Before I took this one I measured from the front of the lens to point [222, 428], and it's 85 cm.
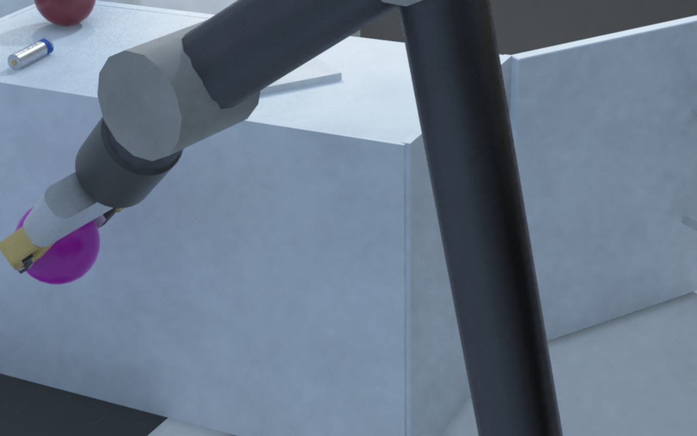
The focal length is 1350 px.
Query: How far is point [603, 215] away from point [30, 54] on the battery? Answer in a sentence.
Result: I get 39 cm.
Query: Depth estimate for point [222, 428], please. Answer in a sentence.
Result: No need to estimate: it's 85 cm.
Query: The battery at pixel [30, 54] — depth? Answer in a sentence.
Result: That's 84 cm.
